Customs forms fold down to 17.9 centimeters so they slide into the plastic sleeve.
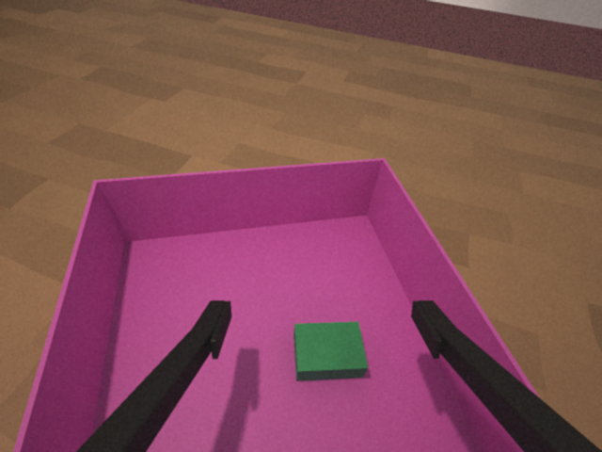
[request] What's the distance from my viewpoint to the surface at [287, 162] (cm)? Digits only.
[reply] 34.1
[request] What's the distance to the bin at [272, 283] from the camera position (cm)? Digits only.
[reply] 23.7
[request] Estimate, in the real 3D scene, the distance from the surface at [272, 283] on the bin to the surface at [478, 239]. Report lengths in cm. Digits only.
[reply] 17.8
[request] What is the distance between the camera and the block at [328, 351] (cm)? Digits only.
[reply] 19.2
